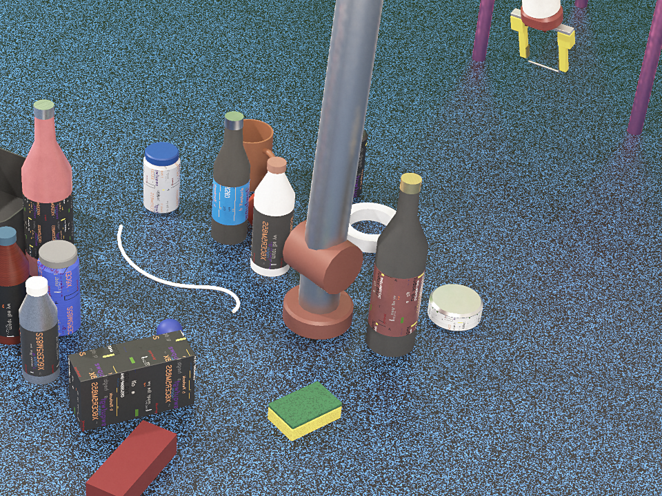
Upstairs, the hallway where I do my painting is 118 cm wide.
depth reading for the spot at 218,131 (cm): 272
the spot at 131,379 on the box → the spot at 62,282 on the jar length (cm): 21
